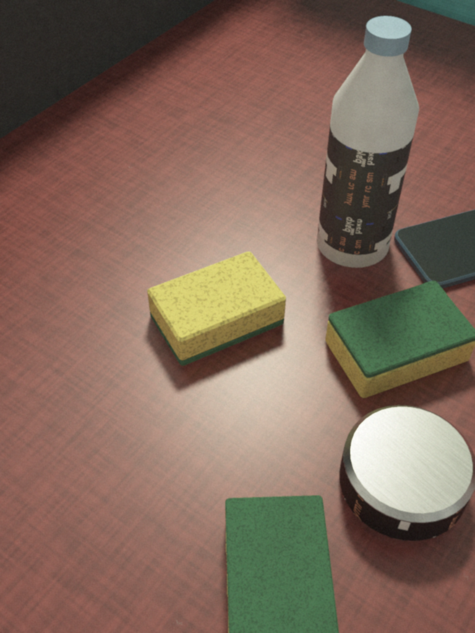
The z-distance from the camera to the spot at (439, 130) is 30 in.
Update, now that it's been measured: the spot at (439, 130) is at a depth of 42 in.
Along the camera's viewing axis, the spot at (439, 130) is 42 in out.
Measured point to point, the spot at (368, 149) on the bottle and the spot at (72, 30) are 21 in apart.
